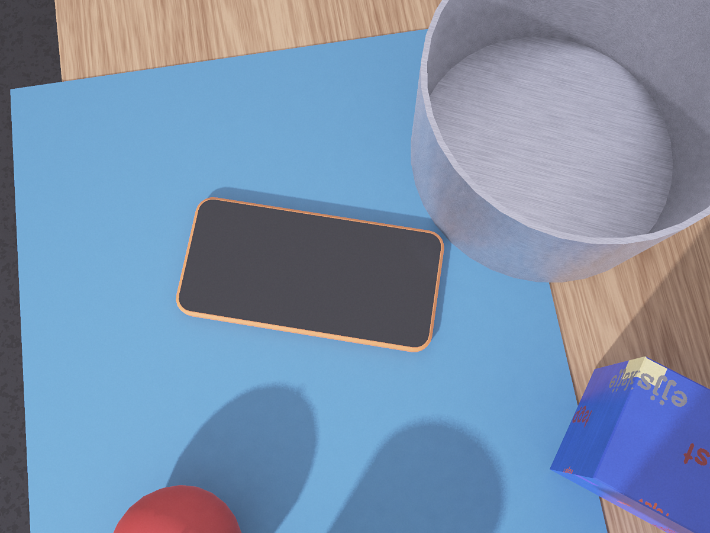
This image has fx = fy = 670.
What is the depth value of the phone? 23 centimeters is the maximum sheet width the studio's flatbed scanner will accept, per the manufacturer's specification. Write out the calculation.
True size ≈ 15.0 cm
Endpoints: (186, 253), (437, 294)
Size in pixels = sqrt((437 - 186)^2 + (294 - 253)^2) = 254 px
Depth = focal length * true size / size in pixels = 670 * 15.0 / 254 = 39.6 cm
